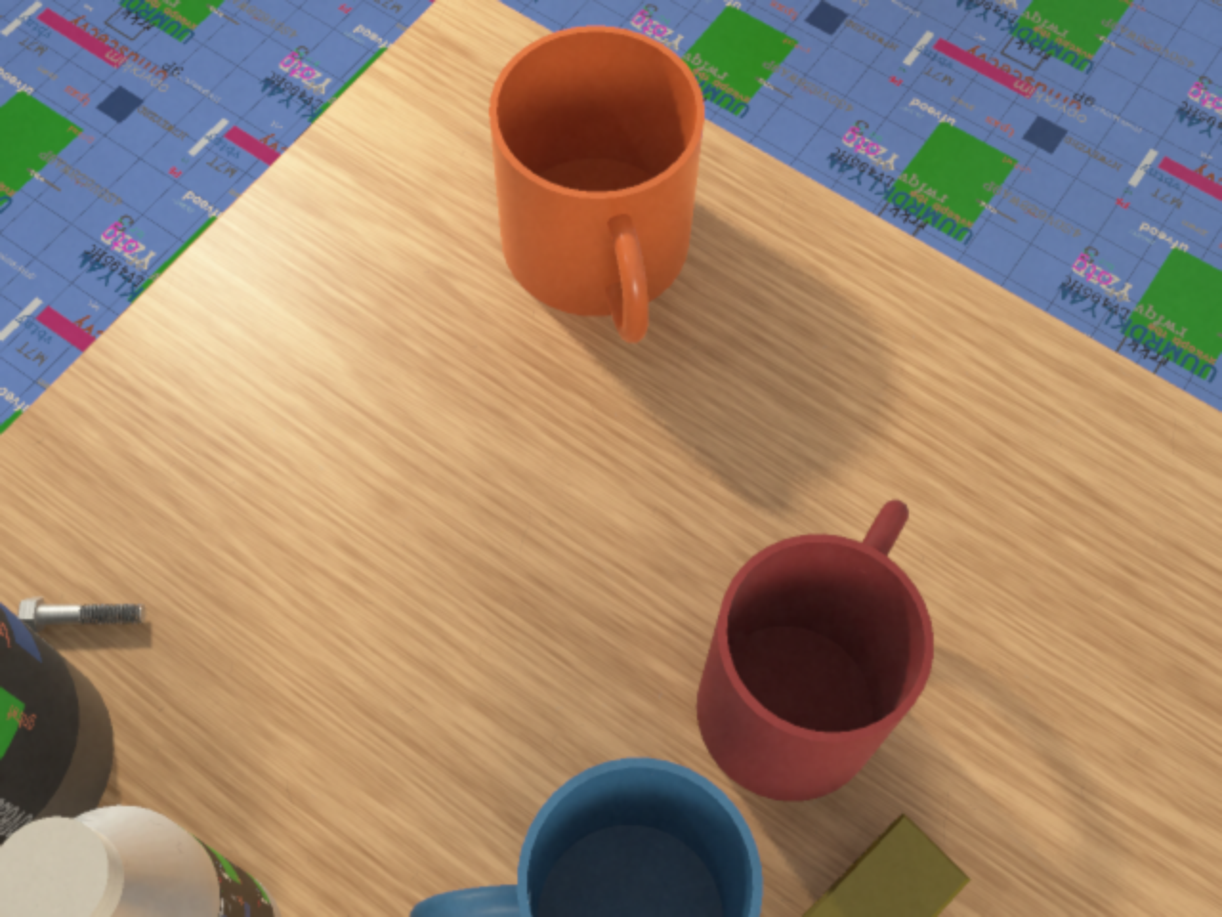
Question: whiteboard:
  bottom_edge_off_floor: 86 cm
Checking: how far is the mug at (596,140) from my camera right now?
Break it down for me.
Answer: Real size ≈ 11.8 cm
Opposite edges: (572, 312), (607, 28)
Size in the image = √((607 - 572)² + (312 - 28)²) = 286 px
Focal length ≈ 1390 px
Depth = focal length × real size / size in the image = 1390 × 11.8 / 286 = 57.3 cm
